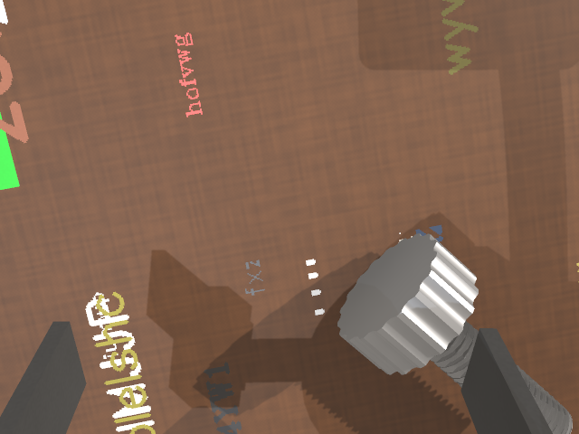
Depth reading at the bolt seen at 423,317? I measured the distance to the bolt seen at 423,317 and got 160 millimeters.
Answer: 160 millimeters
